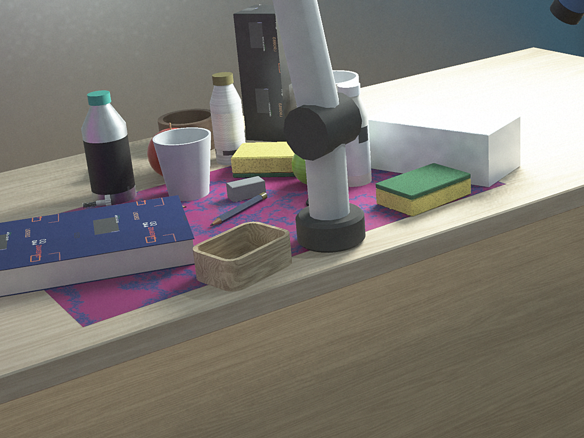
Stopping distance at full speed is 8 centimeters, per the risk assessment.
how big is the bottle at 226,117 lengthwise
12 centimeters
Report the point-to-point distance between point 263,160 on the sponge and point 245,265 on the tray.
36 centimeters
